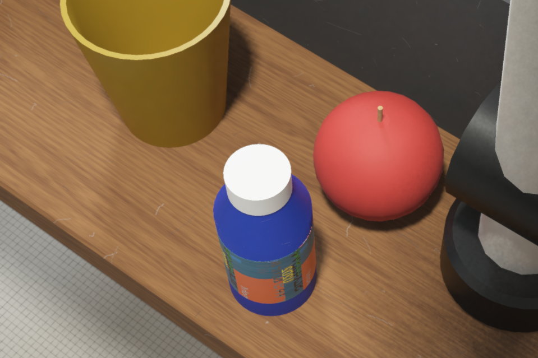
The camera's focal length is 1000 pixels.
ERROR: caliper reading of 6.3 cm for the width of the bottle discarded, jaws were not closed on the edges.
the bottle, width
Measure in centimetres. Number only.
4.5
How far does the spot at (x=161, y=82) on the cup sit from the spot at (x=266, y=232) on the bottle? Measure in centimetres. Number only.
11
